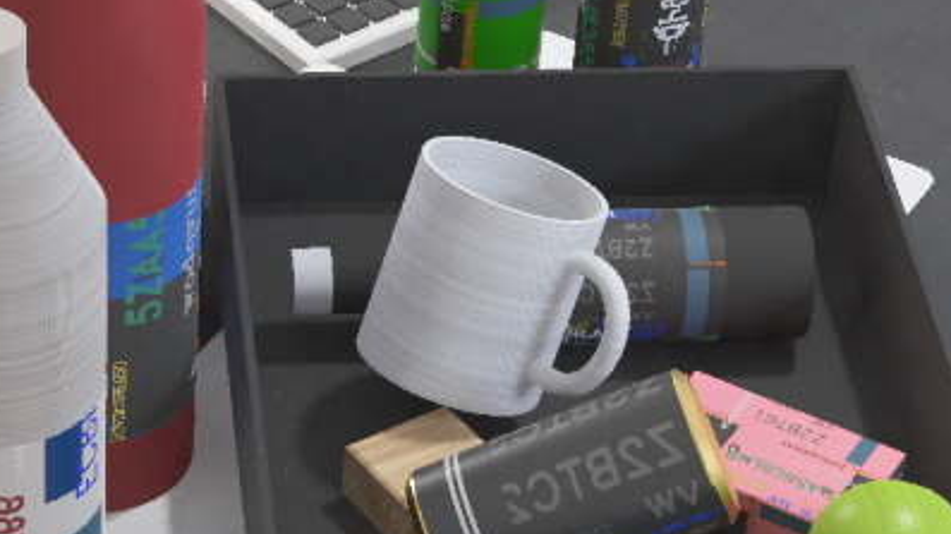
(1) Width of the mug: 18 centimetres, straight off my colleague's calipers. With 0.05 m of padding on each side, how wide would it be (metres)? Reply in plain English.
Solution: It works out to 0.28 m.
